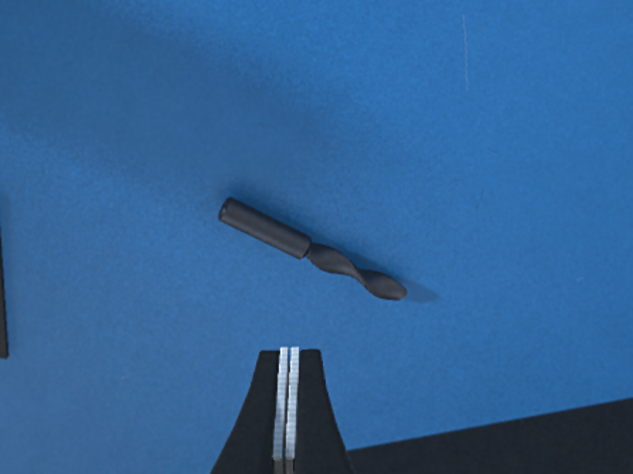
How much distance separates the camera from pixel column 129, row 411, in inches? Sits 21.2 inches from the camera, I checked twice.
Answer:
21.2
